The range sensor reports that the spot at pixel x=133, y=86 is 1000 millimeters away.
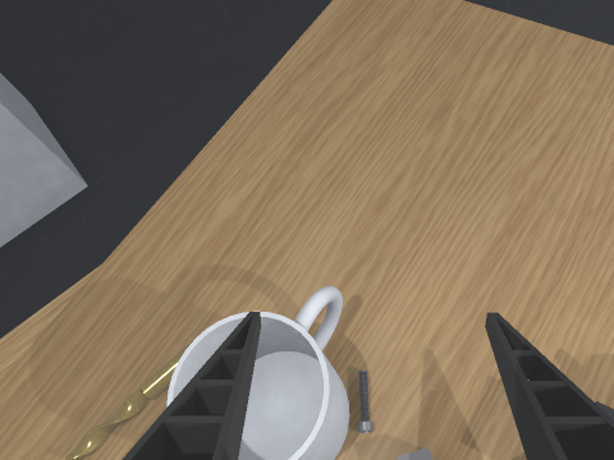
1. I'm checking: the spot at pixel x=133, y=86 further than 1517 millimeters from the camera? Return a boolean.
false
